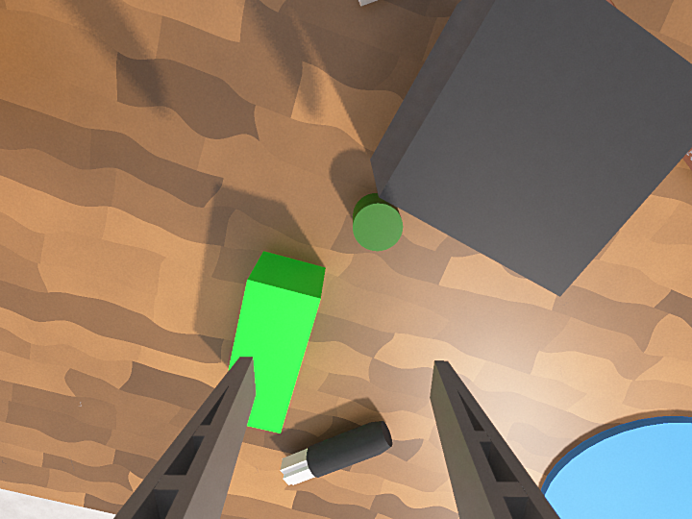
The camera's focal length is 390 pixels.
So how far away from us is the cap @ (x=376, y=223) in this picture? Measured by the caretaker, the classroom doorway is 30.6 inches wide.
around 5.2 inches

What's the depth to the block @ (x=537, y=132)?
around 3.3 inches

